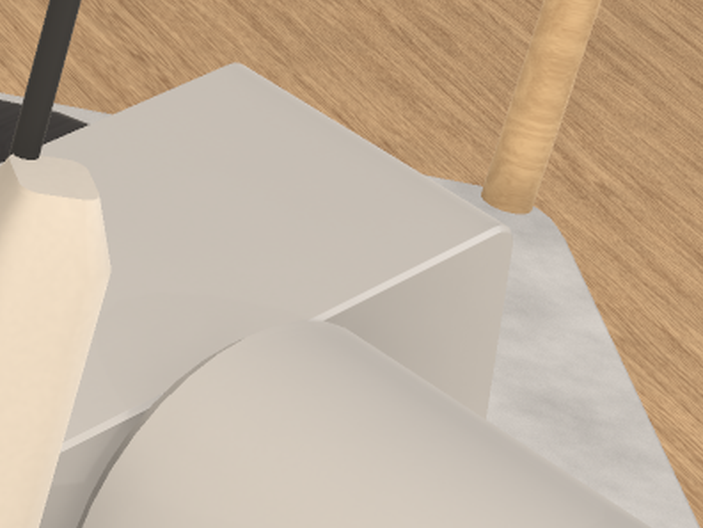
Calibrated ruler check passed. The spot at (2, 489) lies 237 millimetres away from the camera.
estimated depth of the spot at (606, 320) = 2205 millimetres.
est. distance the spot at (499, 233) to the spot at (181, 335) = 40 millimetres.
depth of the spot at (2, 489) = 237 millimetres.
